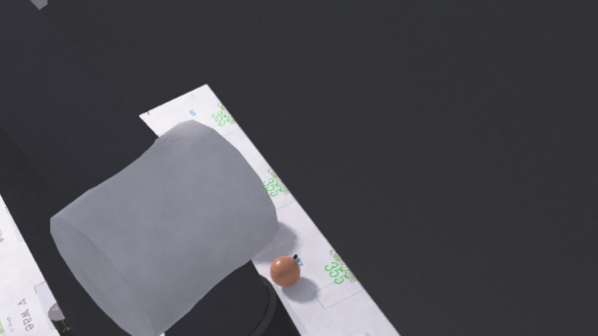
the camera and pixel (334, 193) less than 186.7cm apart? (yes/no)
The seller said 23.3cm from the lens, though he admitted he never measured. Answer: No.
